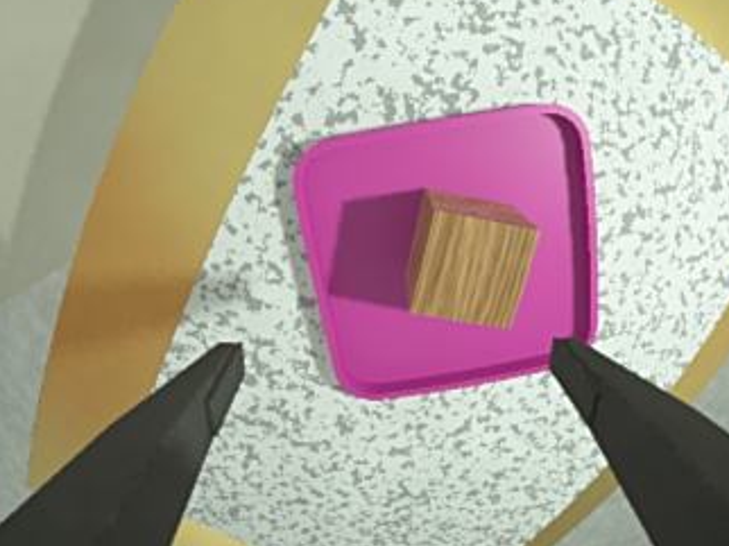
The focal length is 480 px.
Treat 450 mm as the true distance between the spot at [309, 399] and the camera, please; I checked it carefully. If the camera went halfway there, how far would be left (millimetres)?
225 mm
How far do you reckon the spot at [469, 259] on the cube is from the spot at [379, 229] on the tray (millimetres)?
95 mm
